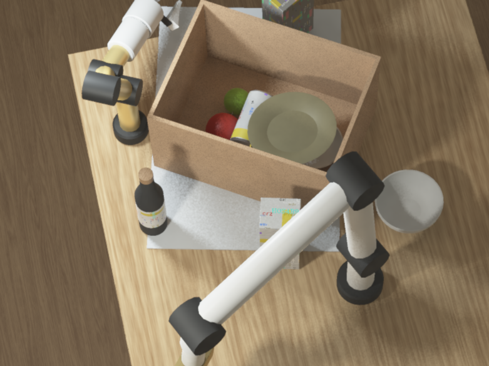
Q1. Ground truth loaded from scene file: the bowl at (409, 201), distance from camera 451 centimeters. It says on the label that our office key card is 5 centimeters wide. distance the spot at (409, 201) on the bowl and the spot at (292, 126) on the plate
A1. I get 35 centimeters.

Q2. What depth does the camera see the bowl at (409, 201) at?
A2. Depth: 451 centimeters.

